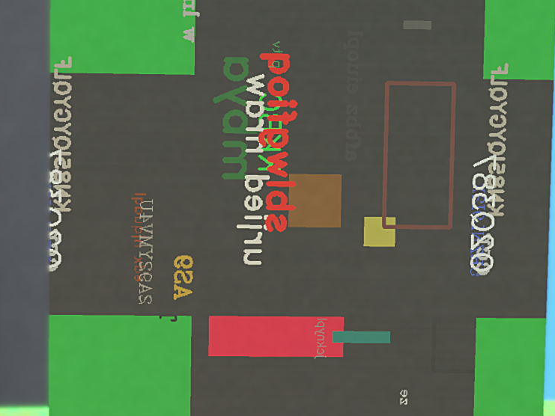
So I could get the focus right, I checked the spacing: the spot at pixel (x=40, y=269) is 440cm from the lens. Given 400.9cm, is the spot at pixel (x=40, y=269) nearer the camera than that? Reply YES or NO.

NO.

